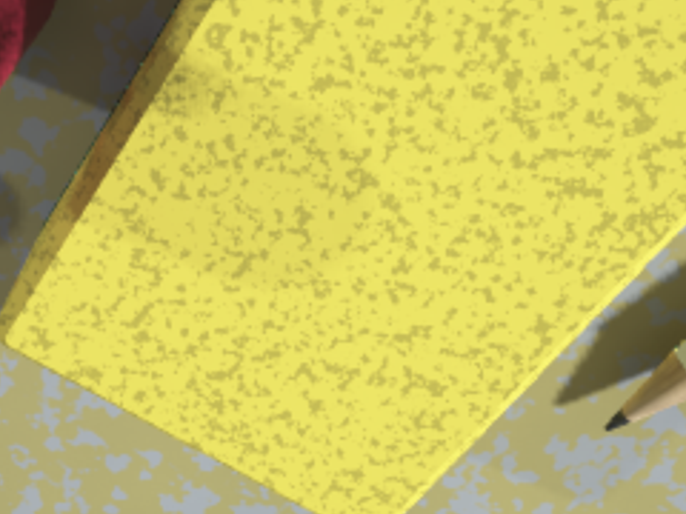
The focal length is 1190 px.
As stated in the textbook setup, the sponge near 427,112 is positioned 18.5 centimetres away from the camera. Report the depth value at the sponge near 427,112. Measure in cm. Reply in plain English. I'll go with the given 18.5 centimetres.
